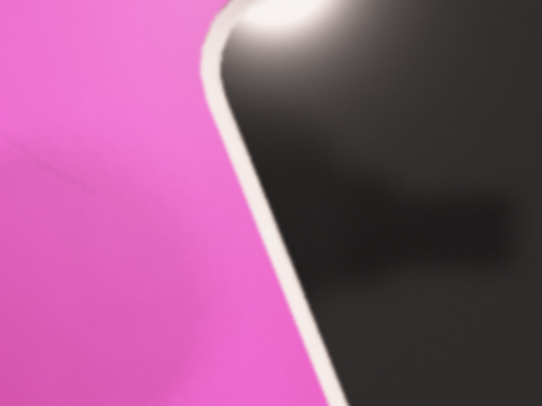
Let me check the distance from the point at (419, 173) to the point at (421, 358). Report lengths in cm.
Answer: The distance is about 2.3 centimetres.
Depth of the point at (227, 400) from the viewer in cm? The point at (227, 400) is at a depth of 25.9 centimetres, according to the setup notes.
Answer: The camera is 25.9 centimetres from the point at (227, 400).
